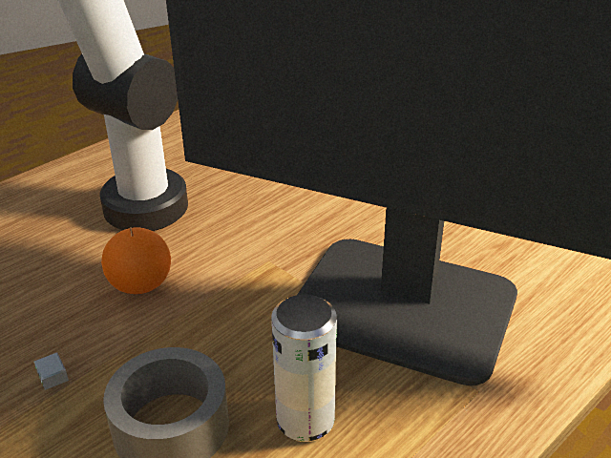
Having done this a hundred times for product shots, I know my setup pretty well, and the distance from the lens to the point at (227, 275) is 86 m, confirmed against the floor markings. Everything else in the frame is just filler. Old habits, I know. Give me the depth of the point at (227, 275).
86 m can't be right. It looks like about 86.4 centimetres.

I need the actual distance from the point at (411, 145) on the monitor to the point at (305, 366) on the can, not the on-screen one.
It comes to 22.8 centimetres.

